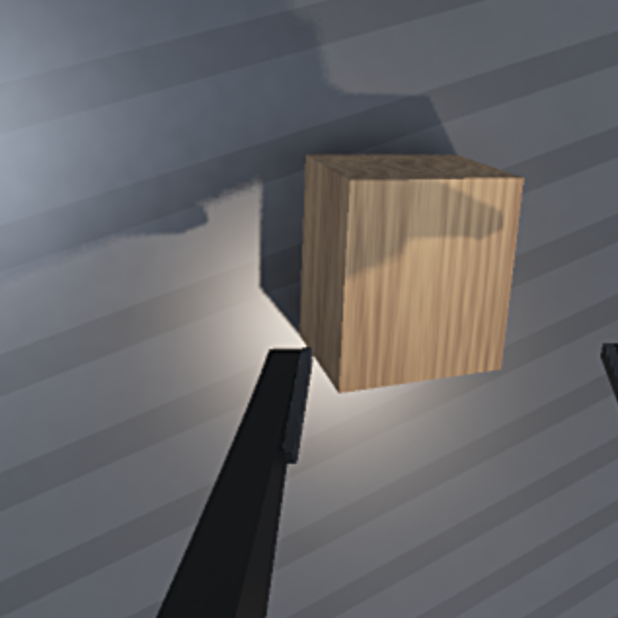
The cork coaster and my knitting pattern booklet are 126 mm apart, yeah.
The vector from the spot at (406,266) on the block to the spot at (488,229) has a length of 23 mm.
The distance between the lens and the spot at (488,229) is 157 mm.
